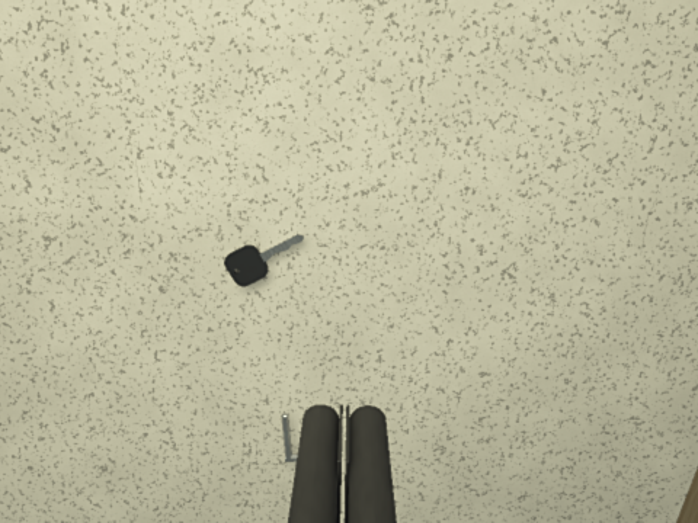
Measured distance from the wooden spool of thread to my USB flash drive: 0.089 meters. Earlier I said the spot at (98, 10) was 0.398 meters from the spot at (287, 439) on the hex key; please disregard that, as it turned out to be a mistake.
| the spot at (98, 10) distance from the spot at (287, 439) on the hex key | 0.32 meters |
